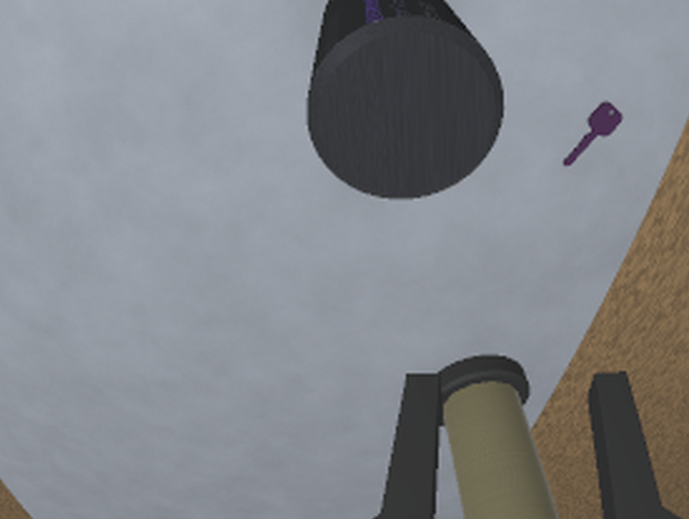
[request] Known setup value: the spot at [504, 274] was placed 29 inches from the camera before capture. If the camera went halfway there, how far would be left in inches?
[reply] 14.5 inches
